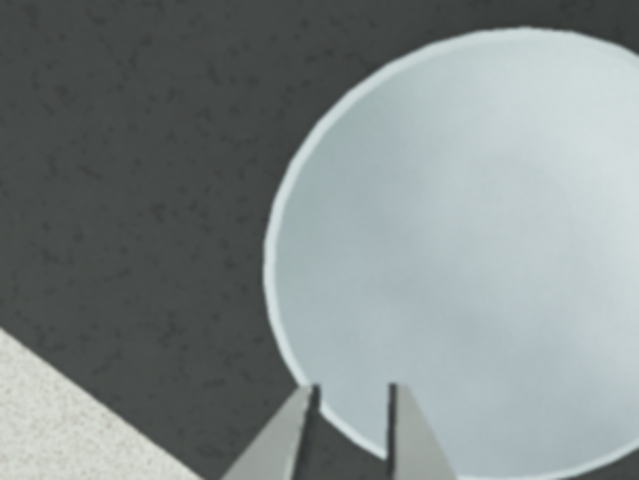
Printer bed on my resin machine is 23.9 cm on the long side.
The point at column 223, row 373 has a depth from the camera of 28 cm.
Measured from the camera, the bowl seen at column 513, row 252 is 24.2 cm away.
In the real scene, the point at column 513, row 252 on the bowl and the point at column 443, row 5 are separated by 9.7 cm, point to point.
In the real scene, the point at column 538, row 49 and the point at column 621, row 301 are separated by 10.8 cm, point to point.
